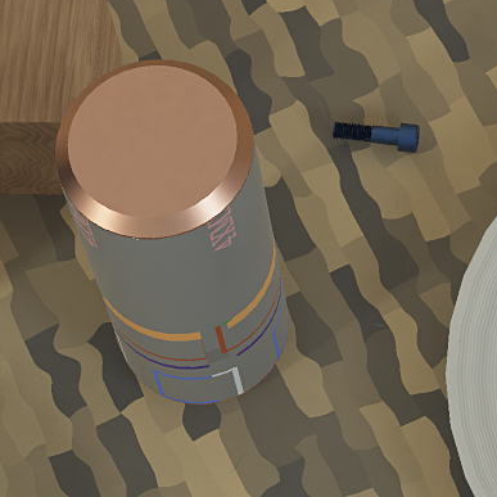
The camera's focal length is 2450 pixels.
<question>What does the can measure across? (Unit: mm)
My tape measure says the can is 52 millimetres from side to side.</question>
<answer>52 millimetres</answer>
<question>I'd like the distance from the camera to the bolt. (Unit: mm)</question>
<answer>791 millimetres from the camera.</answer>
